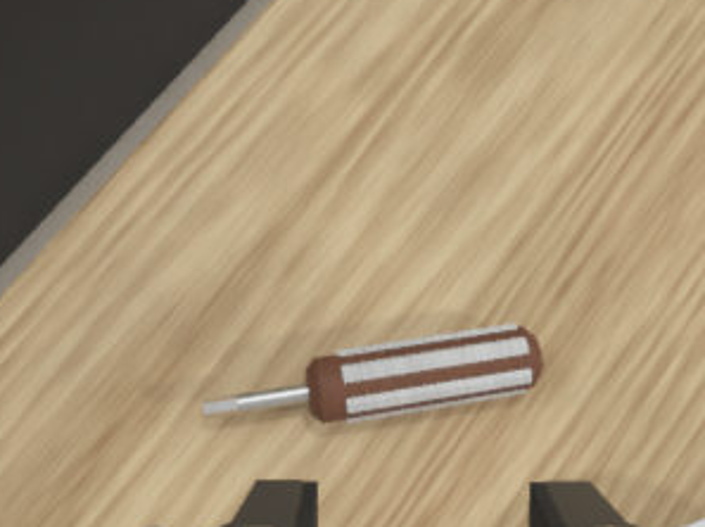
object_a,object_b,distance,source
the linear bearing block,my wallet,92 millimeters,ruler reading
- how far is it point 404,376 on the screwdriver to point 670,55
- 152 millimeters
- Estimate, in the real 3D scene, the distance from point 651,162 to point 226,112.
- 145 millimeters
